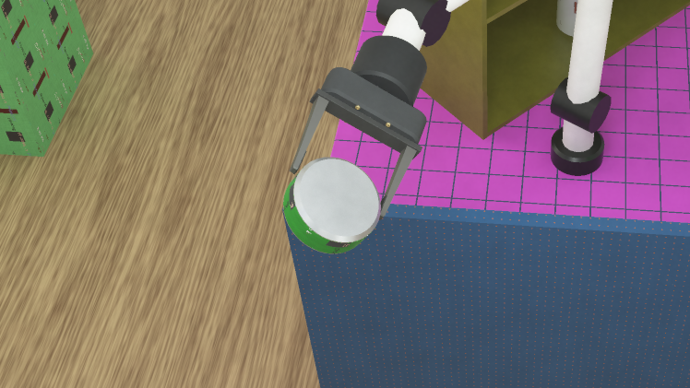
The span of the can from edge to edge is 9 centimetres.
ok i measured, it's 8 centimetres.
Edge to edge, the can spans 8 centimetres.
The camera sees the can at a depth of 93 centimetres.
